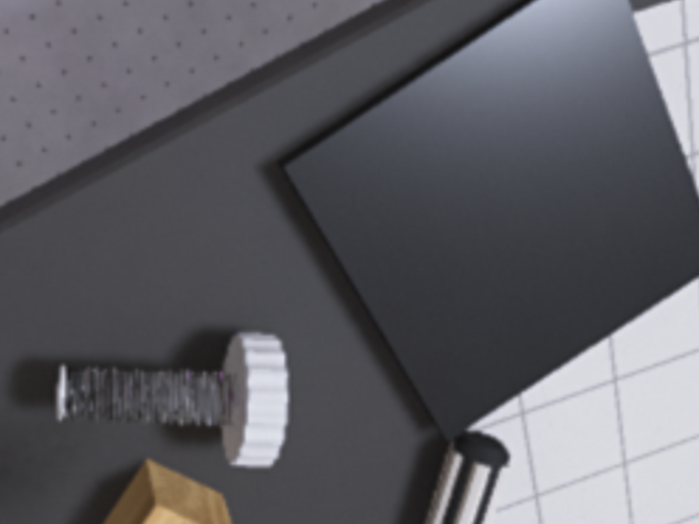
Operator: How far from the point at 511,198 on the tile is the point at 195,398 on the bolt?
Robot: about 4.3 inches
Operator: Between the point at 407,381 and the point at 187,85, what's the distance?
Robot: about 37.2 inches
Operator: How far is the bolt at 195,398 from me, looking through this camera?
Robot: about 9.8 inches
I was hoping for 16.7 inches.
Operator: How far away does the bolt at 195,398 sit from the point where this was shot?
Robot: about 9.8 inches
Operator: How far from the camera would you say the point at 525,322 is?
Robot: about 11.4 inches
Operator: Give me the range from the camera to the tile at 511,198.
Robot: about 10.9 inches
